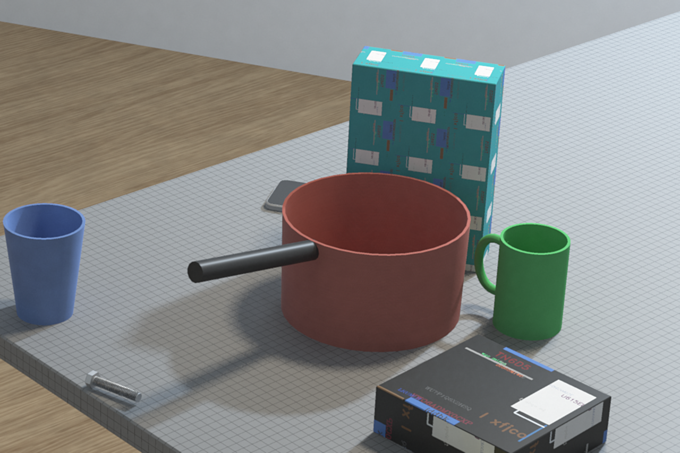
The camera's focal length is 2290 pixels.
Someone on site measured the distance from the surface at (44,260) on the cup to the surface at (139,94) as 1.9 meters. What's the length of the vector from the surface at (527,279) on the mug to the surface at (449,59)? Approx. 0.2 meters.
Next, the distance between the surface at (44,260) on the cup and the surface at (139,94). 1.9 meters.
